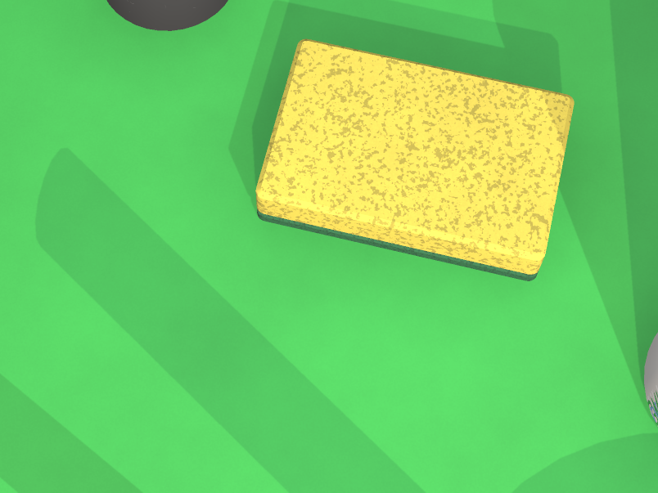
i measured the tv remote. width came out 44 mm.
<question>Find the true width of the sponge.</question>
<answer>76 mm</answer>
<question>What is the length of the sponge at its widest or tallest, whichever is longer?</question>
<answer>112 mm</answer>
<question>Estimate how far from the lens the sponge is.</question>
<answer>565 mm</answer>
